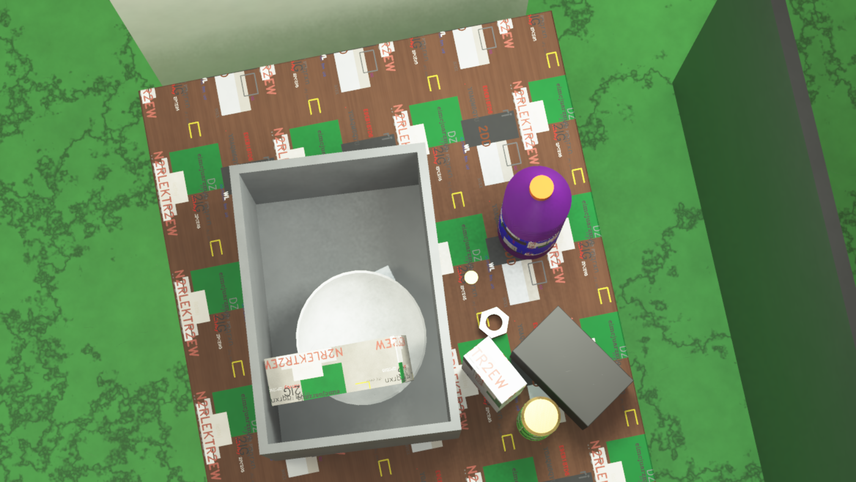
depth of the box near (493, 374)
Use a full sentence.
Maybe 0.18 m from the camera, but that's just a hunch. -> Measured from the camera, the box near (493, 374) is 2.21 m away.
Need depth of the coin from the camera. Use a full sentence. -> The coin has a depth from the camera of 2.41 m.
